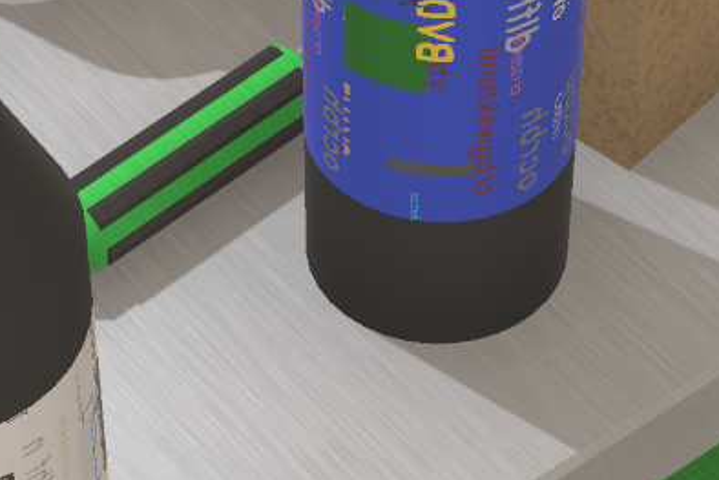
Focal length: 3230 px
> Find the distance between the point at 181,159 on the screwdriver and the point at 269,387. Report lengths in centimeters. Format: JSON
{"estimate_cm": 5.8}
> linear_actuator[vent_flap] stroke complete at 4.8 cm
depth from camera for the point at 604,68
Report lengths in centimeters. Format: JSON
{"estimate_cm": 73.6}
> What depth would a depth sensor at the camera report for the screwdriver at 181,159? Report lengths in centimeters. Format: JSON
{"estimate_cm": 72.7}
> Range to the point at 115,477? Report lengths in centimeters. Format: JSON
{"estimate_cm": 69.2}
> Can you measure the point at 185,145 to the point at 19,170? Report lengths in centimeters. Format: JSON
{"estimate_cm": 19}
